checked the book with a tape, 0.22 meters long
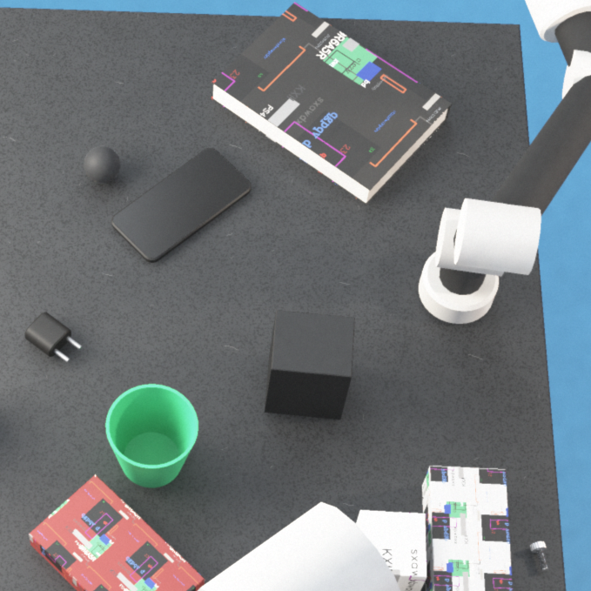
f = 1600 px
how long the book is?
0.22 meters
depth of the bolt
1.51 meters
